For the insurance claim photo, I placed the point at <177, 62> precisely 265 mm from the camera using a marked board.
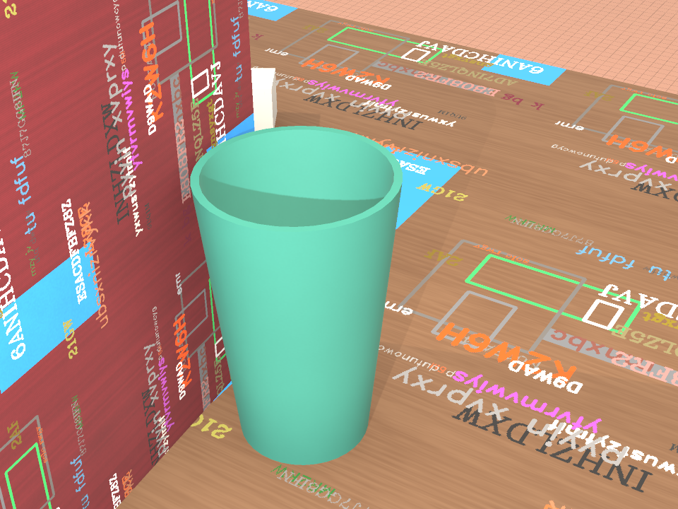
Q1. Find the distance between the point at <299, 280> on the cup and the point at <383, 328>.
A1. approximately 99 mm

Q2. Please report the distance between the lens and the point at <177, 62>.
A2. 265 mm

